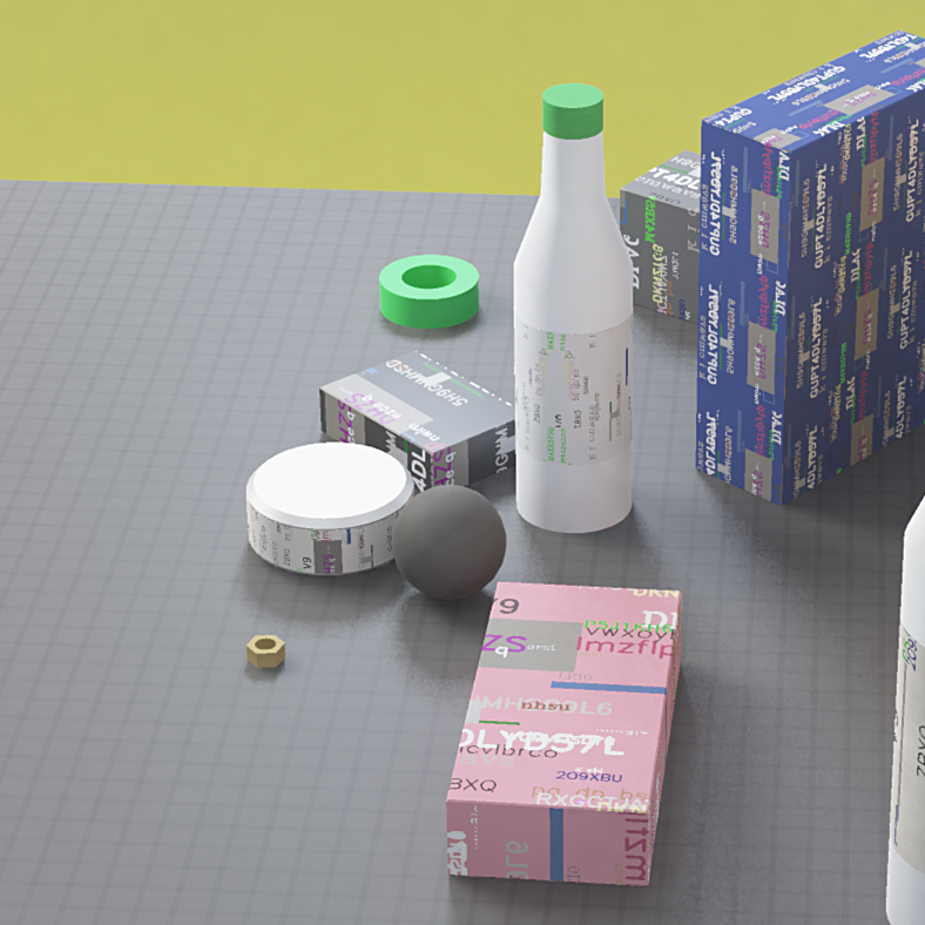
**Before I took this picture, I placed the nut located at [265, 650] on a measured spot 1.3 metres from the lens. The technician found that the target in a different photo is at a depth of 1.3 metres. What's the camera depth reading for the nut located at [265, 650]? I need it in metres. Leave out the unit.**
1.3

